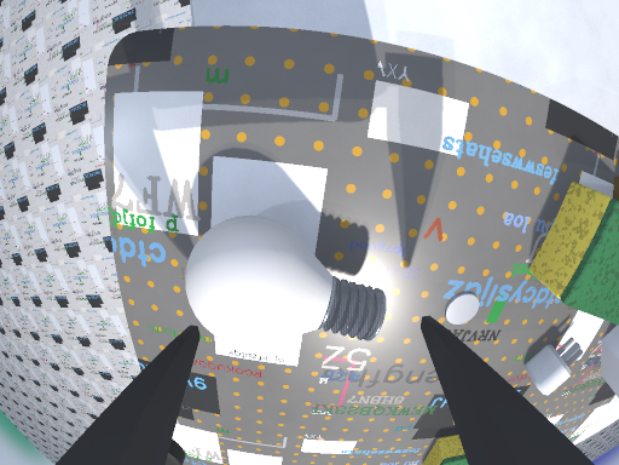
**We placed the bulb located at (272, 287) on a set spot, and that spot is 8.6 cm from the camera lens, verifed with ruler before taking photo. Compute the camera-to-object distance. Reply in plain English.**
The answer is 8.6 cm.

